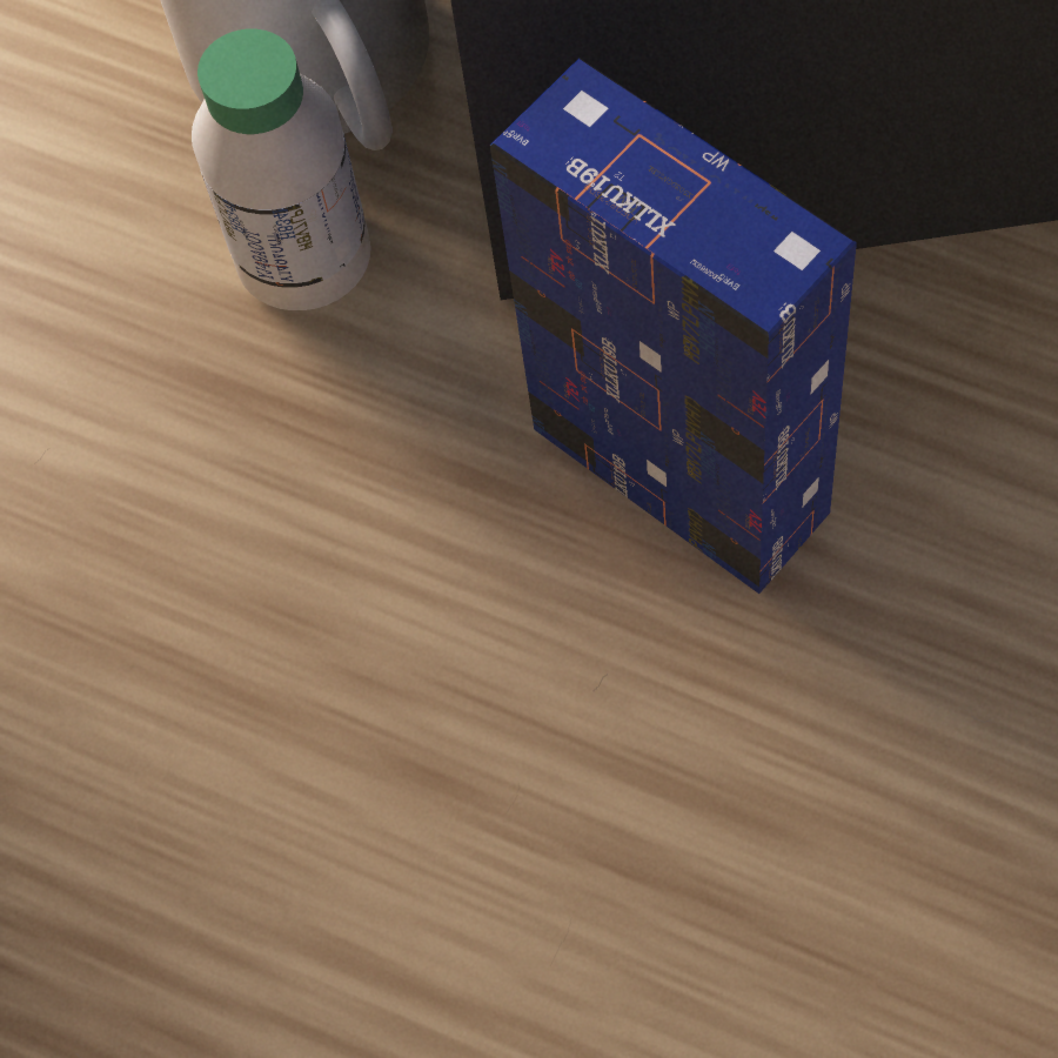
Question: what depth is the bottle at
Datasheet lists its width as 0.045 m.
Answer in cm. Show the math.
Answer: True span = 4.5 cm (from the question)
Opposite edges: (209, 191), (346, 146)
Span in pixels = sqrt((346 - 209)**2 + (191 - 146)**2) = 144 px
Focal length ~ 2280 px
Distance = focal length * true span / span in pixels = 2280 * 4.5 / 144 = 71.2 cm
